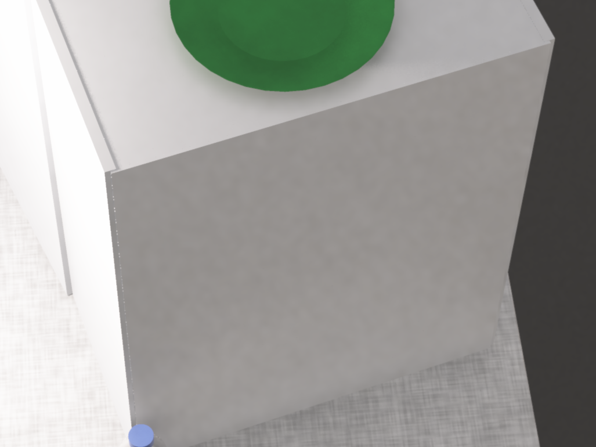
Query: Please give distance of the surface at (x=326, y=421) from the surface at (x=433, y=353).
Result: 0.16 meters.
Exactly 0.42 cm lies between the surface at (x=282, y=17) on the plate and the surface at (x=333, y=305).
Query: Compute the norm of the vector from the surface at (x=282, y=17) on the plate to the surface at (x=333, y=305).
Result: It looks closer to 0.42 meters, so I'd double-check that 0.42 cm.
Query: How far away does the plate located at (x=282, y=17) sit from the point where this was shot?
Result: 2.1 meters.
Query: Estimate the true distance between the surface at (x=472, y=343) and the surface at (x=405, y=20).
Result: 0.63 meters.
